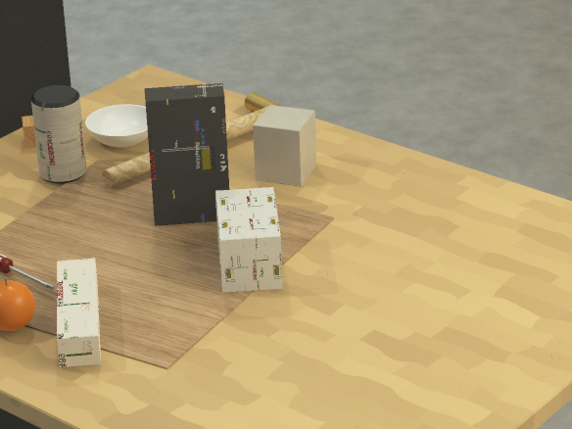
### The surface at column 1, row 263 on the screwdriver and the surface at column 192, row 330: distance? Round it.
About 0.3 m

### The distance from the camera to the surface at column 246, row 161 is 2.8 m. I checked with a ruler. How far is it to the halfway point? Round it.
1.4 m

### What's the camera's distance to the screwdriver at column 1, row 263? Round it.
About 2.5 m

